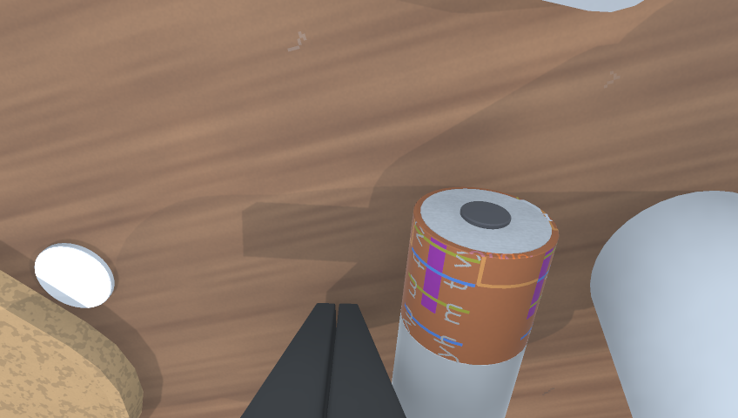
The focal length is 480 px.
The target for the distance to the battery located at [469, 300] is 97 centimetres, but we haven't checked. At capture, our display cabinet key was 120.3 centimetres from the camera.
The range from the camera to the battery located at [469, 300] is 10.2 centimetres.
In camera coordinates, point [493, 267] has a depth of 9.7 centimetres.
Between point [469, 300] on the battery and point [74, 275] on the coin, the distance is 11.6 centimetres.
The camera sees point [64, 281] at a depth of 14.3 centimetres.
